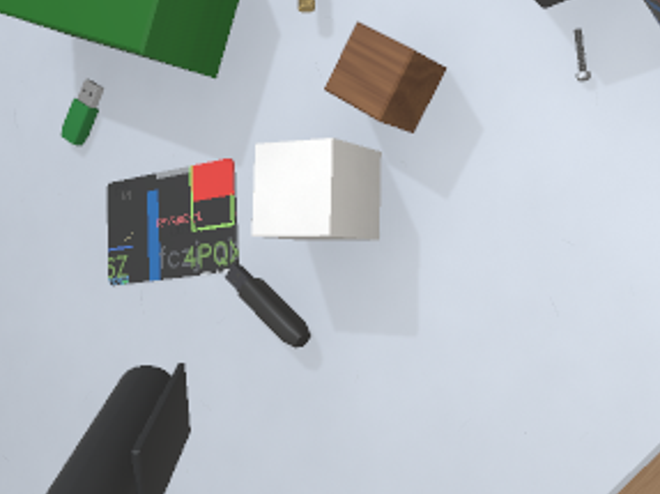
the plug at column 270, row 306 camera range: 34.4 centimeters.
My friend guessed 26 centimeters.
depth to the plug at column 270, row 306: 34.4 centimeters.
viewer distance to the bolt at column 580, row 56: 27.9 centimeters.
